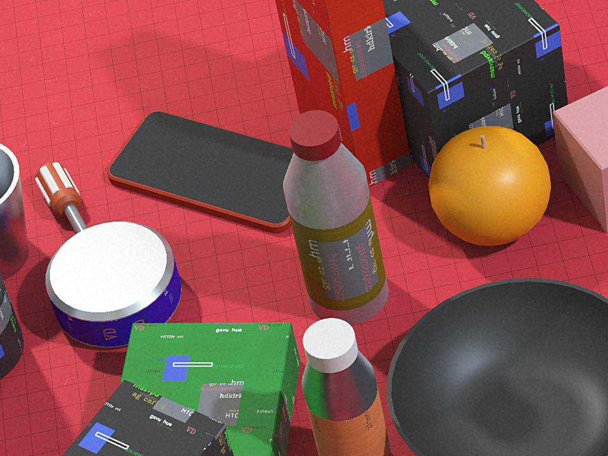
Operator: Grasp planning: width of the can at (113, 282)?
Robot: The can at (113, 282) has a width of 0.08 m.
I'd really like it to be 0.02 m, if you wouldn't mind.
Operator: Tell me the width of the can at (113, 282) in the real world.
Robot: Width-wise, the can at (113, 282) comes in at 0.08 m.
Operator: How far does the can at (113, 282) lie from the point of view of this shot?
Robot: Relative to the camera, the can at (113, 282) sits at a depth of 1.65 m.
